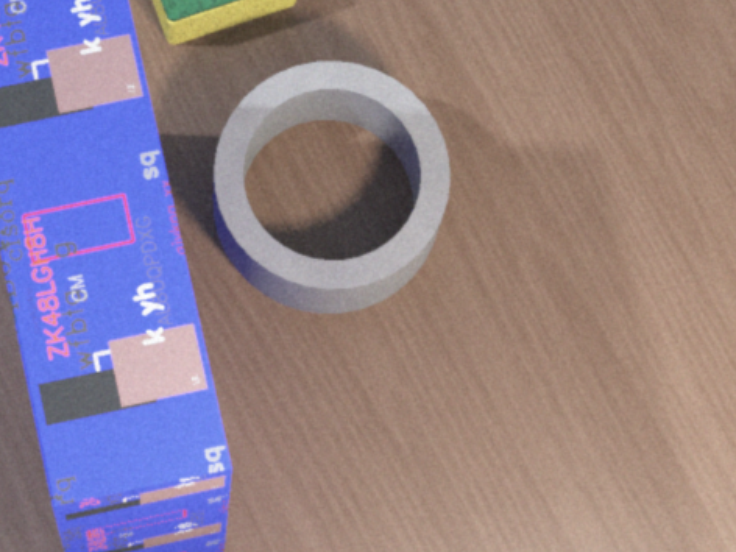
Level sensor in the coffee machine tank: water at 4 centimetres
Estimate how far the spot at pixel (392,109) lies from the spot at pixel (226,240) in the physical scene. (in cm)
9
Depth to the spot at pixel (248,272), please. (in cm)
133
